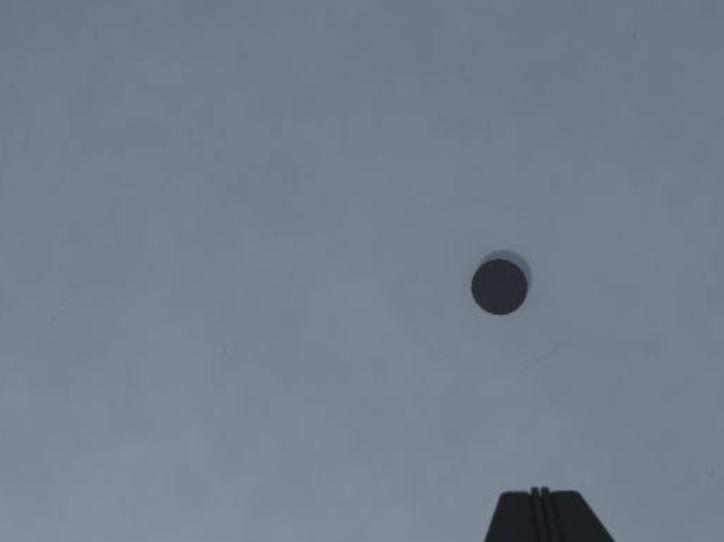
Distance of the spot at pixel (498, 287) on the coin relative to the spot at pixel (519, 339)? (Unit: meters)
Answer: The Euclidean distance from the spot at pixel (498, 287) on the coin to the spot at pixel (519, 339) measures 0.02 m.
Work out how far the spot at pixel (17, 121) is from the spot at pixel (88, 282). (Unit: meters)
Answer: Measured point to point, the spot at pixel (17, 121) and the spot at pixel (88, 282) are 0.07 m apart.
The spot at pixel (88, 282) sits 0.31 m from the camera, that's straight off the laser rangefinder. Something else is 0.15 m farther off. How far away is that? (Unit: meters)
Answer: Going by the figure you gave, it's 0.46 m.
